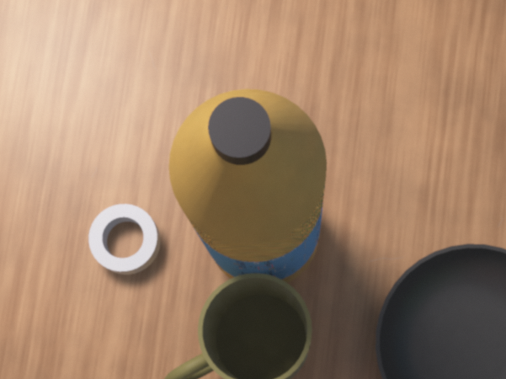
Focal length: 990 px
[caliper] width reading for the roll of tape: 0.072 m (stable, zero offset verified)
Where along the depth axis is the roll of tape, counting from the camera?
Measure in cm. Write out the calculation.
True size = 7.2 cm (from the question)
Endpoints: (99, 214), (149, 264)
Apparent size = sqrt((149 - 99)^2 + (264 - 214)^2) = 71 px
Distance from the camera = focal length * true size / apparent size = 990 * 7.2 / 71 = 100.4 cm
